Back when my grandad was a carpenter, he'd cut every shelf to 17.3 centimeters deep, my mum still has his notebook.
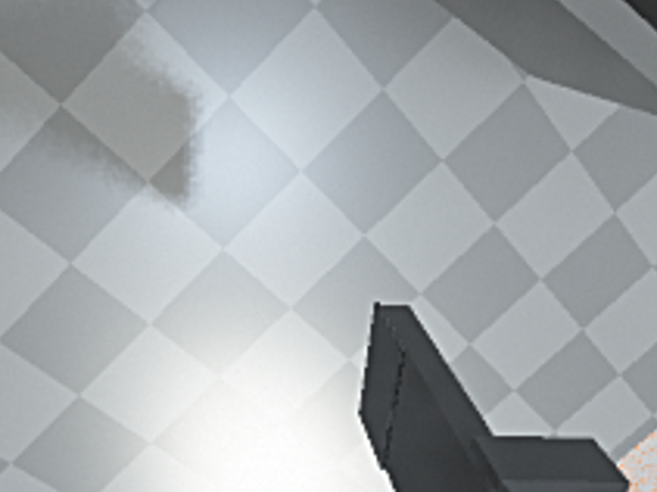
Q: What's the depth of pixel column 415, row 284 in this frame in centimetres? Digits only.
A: 22.1
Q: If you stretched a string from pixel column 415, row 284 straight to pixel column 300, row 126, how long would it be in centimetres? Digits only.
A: 6.2
